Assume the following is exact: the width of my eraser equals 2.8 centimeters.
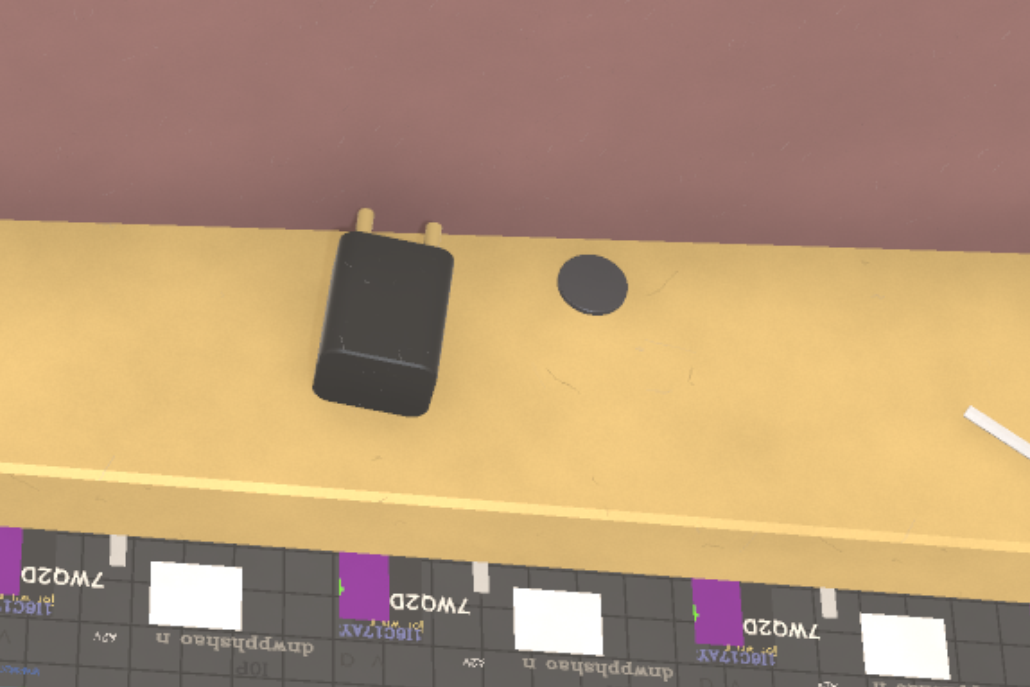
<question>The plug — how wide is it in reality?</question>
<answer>My estimate is 3.1 centimeters.</answer>
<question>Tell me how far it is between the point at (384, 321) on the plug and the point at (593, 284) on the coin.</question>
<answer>Around 7.5 centimeters.</answer>
